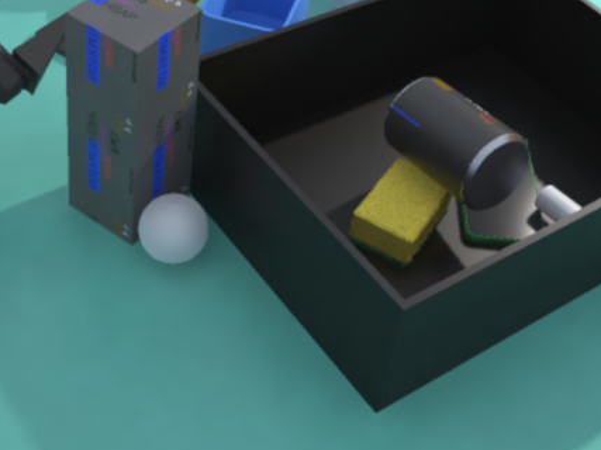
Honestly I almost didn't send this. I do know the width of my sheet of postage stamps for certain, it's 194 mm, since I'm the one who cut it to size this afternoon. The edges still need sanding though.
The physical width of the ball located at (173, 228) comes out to 54 mm.
